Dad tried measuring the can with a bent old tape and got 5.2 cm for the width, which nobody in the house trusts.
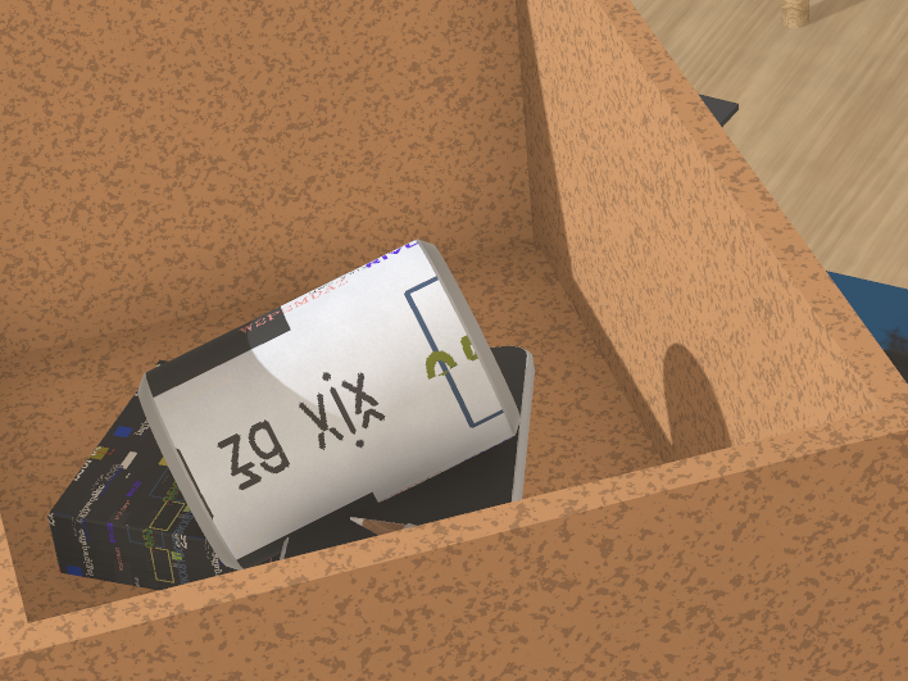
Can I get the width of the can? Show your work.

Distance ≈ 89.8 cm
Edge pixels: (278, 306), (377, 502)
Span in pixels = √((377 − 278)² + (502 − 306)²) = 220 px
Focal length ≈ 2720 px
True span = distance × span in pixels ÷ focal length = 89.8 × 220 ÷ 2720 = 7.3 cm
